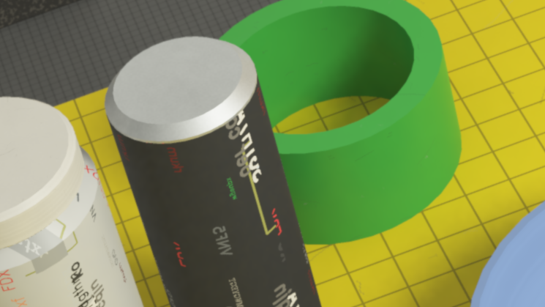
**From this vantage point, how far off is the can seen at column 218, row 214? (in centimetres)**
85.4

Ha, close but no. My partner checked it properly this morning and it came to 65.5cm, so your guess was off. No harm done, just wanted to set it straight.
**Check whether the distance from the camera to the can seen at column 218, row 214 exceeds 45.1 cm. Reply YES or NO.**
YES.

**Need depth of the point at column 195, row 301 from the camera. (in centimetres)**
67.9

